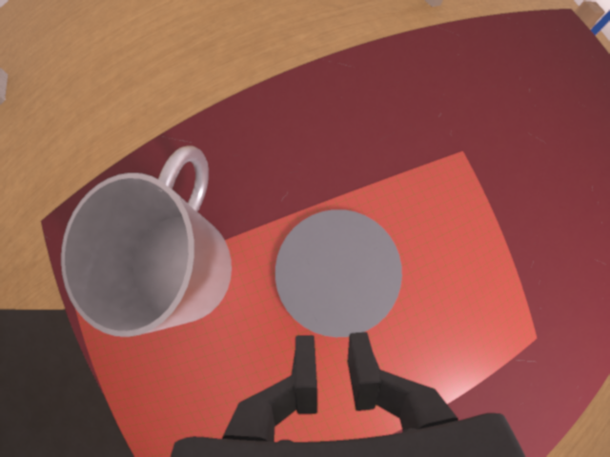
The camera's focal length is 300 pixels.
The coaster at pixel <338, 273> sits 23 centimetres from the camera.
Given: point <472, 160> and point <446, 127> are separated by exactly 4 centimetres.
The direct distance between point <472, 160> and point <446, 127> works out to 4 centimetres.
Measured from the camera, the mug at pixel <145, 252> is 21 centimetres away.
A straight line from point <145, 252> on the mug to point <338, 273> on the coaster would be 15 centimetres long.
